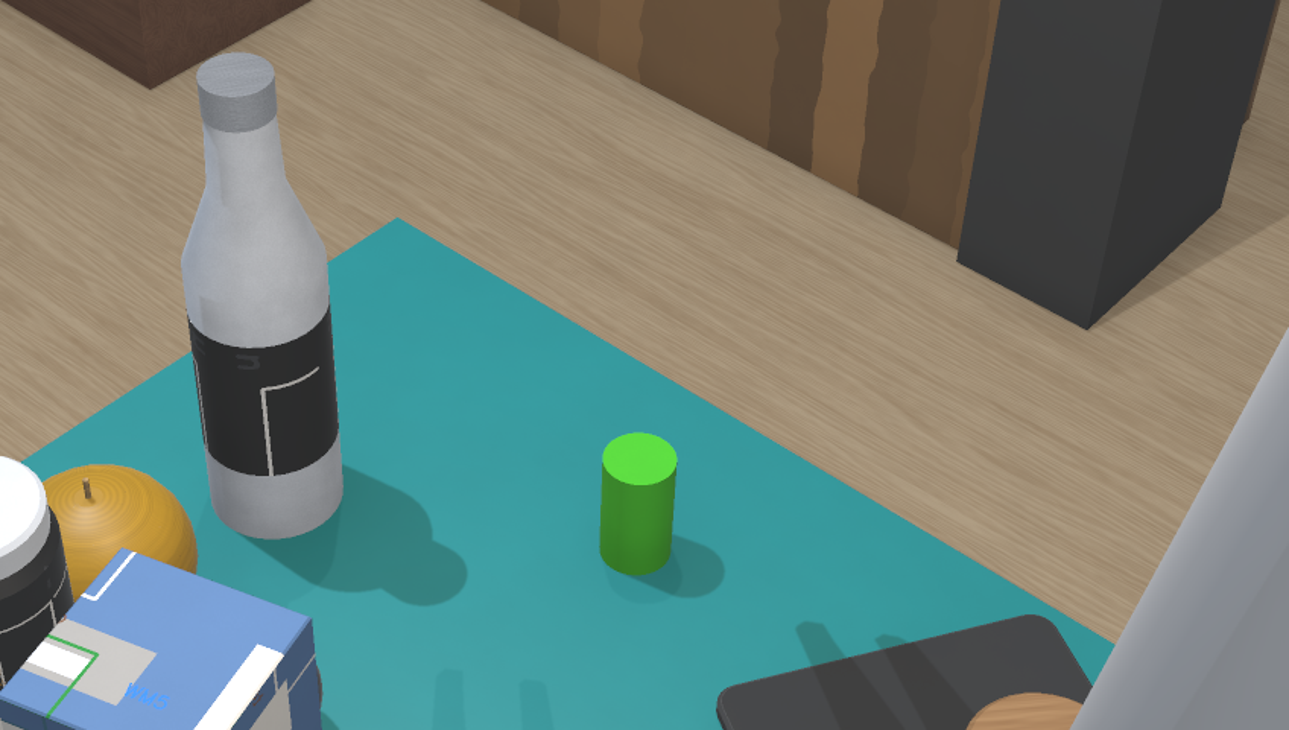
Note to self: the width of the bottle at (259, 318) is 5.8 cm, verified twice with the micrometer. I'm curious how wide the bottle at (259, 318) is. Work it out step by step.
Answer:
Actual span ~ 5.8 cm (your figure)
No estimate is needed, so the answer is 5.8 cm.
